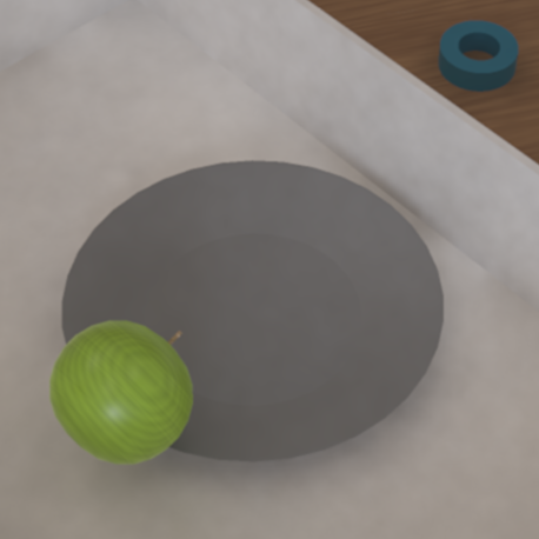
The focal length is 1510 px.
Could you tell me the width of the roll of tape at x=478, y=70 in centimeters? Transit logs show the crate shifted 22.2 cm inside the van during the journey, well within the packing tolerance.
5.8 cm

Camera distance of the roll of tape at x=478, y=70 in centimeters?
112.8 cm

